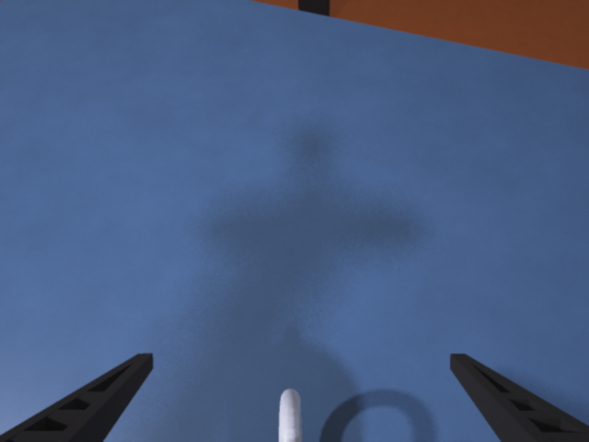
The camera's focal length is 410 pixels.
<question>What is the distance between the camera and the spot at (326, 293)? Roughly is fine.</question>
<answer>12 inches</answer>
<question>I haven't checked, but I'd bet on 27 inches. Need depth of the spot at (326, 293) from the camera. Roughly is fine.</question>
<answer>12 inches</answer>
